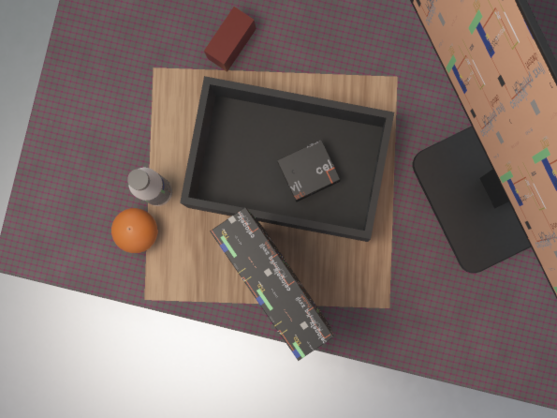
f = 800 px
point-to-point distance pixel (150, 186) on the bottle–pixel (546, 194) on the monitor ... 57cm
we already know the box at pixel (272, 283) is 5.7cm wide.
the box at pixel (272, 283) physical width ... 5.7cm
